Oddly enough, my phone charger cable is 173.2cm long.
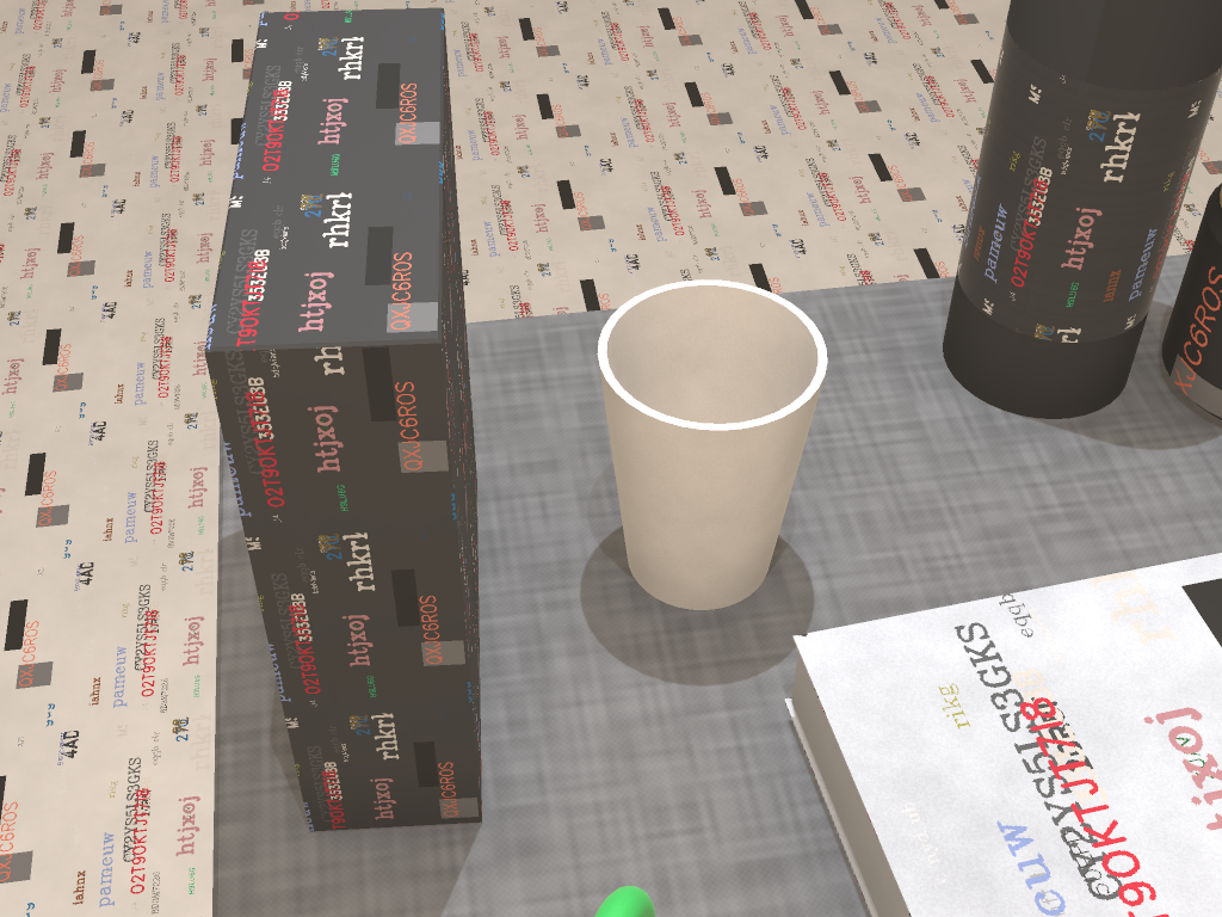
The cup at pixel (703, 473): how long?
approx. 11.3cm
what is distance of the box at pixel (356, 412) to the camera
approx. 38.7cm
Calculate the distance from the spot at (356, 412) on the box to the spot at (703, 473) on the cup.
approx. 15.8cm
